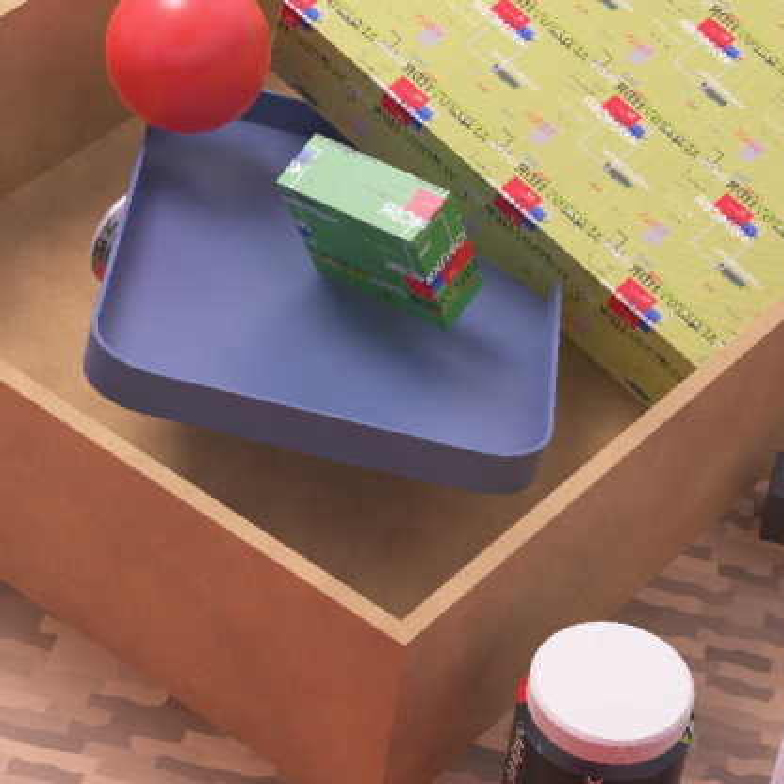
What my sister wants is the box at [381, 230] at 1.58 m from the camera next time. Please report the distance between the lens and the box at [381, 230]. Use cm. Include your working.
Real size ≈ 10.4 cm
Edges: (278, 183), (482, 277)
Apparent size = √((482 - 278)² + (277 - 183)²) = 225 px
Focal length ≈ 3260 px
Distance from the camera = focal length · real size / apparent size = 3260 · 10.4 / 225 = 150.7 cm
